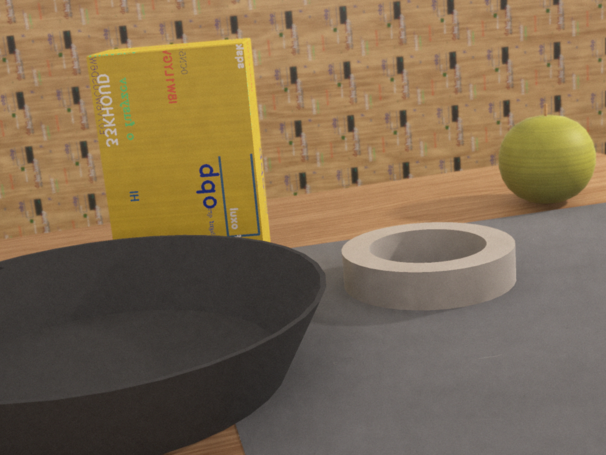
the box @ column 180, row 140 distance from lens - 583 mm.
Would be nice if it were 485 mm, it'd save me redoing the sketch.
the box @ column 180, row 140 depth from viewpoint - 583 mm.
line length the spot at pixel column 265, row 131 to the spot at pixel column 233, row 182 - 3101 mm.
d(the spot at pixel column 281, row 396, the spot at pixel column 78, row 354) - 133 mm.
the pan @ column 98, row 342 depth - 517 mm.
